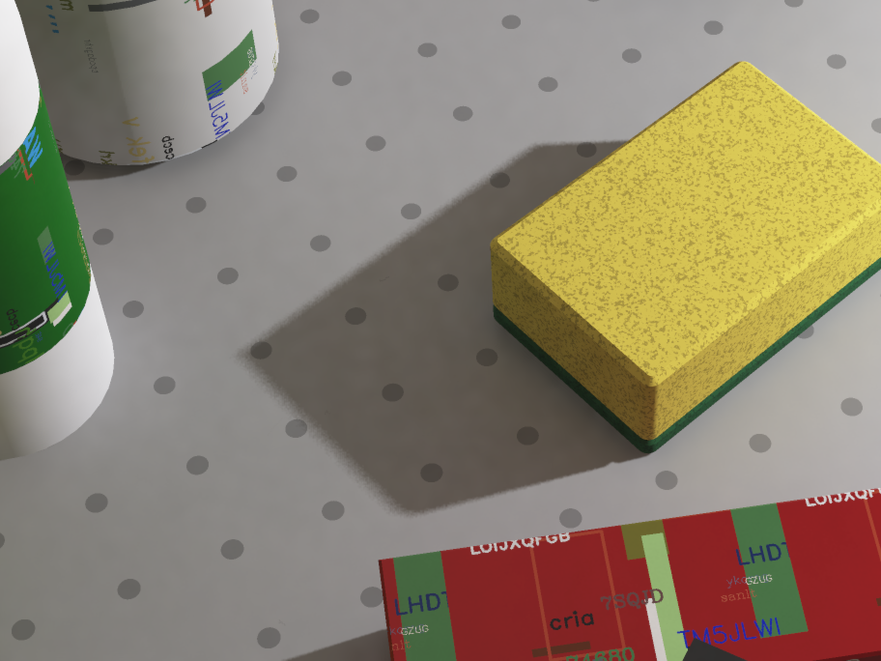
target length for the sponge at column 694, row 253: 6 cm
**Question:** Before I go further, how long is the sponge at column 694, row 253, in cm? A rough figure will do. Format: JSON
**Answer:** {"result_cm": 11}

